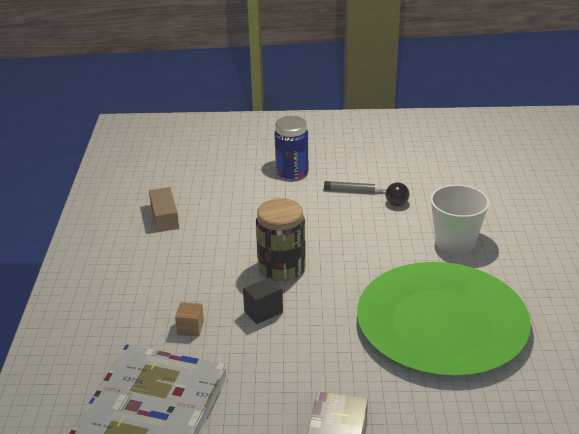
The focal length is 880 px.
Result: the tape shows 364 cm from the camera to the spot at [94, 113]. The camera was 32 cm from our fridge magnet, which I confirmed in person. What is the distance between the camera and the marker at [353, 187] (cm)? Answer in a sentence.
The depth at the marker at [353, 187] is 179 cm.

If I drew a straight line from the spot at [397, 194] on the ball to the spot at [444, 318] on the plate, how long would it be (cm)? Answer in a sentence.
The vector from the spot at [397, 194] on the ball to the spot at [444, 318] on the plate has a length of 34 cm.

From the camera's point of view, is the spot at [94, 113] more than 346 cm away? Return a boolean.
true

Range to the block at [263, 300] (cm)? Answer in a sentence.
Measured from the camera, the block at [263, 300] is 145 cm away.

